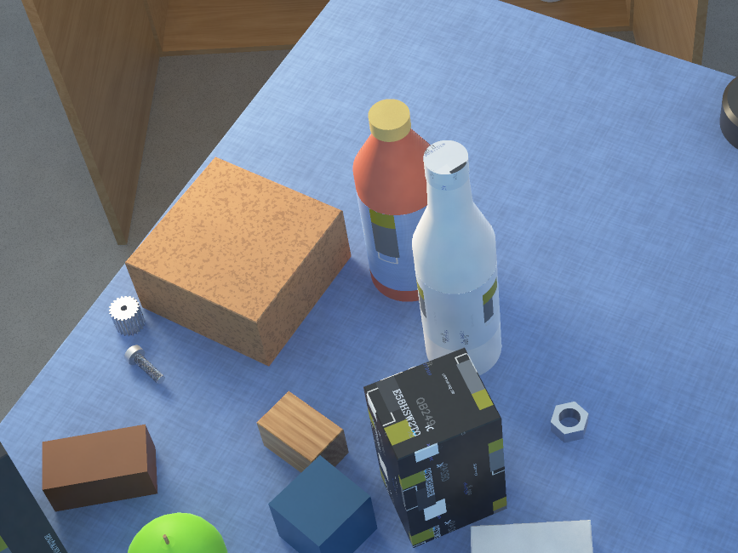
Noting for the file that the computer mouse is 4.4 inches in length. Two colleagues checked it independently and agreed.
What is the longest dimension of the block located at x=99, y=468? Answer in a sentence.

I'd say 3.1 inches.

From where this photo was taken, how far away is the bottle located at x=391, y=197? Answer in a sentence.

The depth is 43.5 inches.

